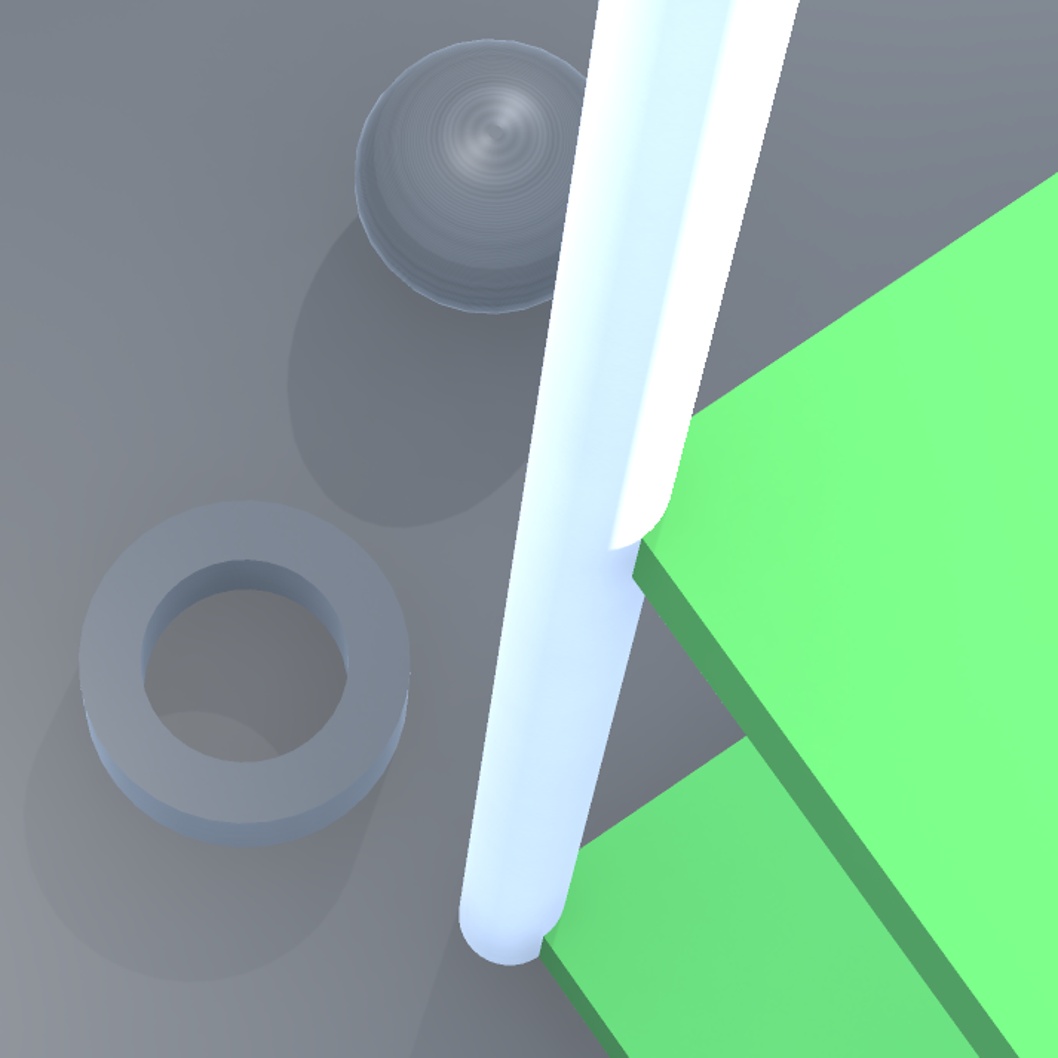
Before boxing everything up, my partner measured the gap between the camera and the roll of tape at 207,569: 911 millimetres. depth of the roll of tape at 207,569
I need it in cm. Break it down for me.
Distance = 91.1 cm (from the question)
Answer: 91.1 cm
